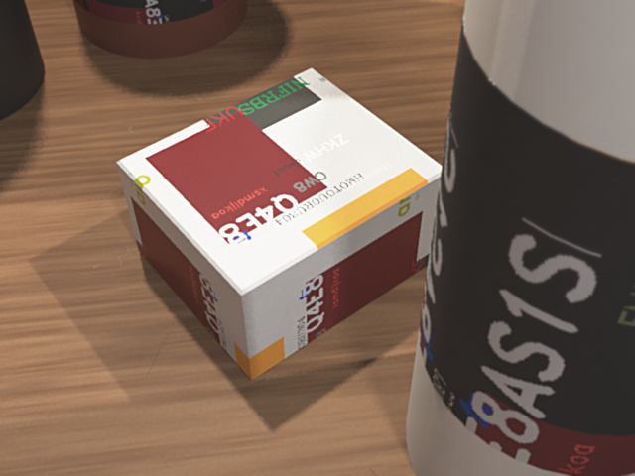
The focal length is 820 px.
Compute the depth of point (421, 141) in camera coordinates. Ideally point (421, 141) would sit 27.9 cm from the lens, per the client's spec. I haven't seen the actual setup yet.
Maybe 27.5 cm.
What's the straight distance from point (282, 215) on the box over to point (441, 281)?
Approximately 6.5 cm.
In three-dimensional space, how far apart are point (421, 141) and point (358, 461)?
That's roughly 11.9 cm.
